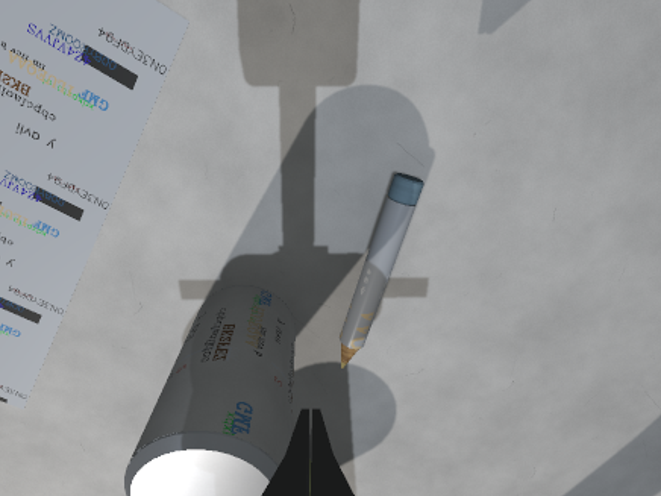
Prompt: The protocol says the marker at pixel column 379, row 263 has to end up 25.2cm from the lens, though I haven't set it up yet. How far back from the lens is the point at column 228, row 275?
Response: I'd estimate 25.5cm.

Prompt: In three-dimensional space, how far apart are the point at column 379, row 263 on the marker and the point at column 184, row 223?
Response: 11.9cm or so.

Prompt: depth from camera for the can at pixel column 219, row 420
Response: About 15.6cm from the camera.

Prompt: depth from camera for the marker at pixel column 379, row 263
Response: Estimated at 23.8cm.

